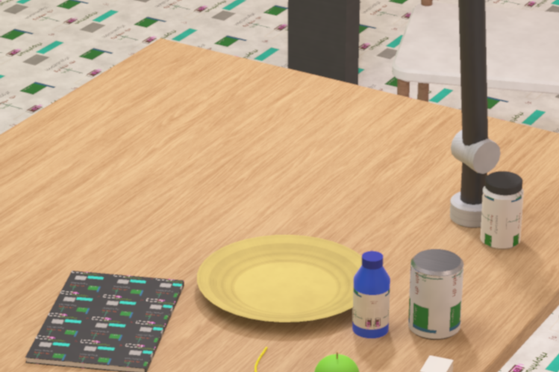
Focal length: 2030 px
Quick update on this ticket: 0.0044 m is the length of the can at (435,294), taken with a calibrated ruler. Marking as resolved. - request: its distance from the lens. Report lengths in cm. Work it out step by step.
0.0044 m can't be right, so I'll go by the picture.
Actual size ≈ 12.6 cm
Endpoints: (434, 339), (437, 249)
Size in the image = √((437 - 434)² + (339 - 249)²) = 90 px
Depth = focal length · actual size / size in the image = 2030 · 12.6 / 90 = 284.2 cm
